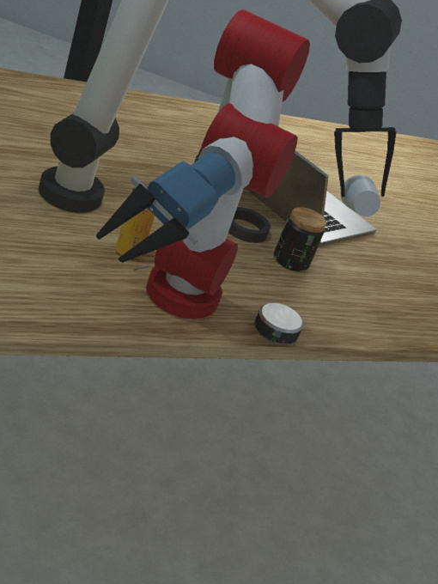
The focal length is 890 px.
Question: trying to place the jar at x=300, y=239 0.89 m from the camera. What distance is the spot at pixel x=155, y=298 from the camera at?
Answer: 1.57 m

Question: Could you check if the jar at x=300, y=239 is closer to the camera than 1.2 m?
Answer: no

